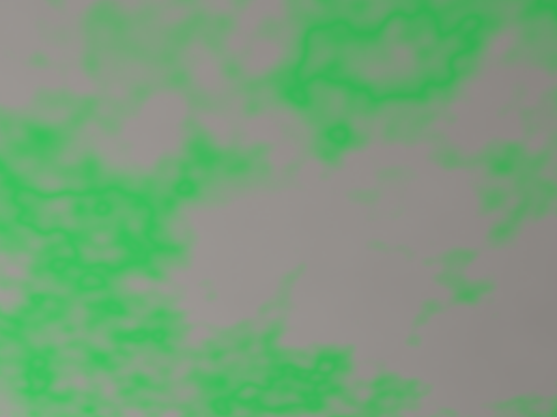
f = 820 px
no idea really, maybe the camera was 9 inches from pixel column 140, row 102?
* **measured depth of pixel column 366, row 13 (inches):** 6
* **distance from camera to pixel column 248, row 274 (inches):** 8
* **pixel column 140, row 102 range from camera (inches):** 7
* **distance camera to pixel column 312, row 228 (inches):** 7
